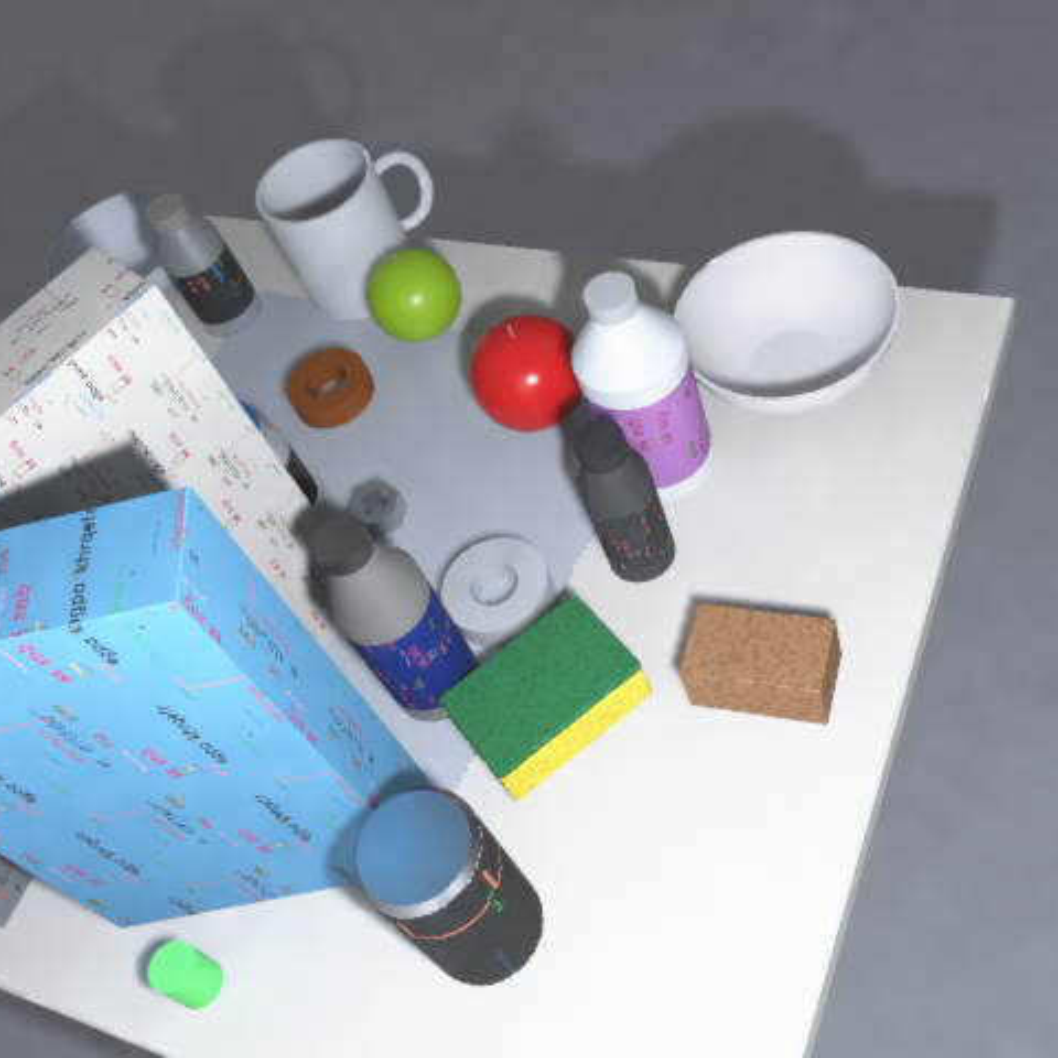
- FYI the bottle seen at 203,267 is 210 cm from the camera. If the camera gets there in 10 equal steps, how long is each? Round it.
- It works out to 21 cm.
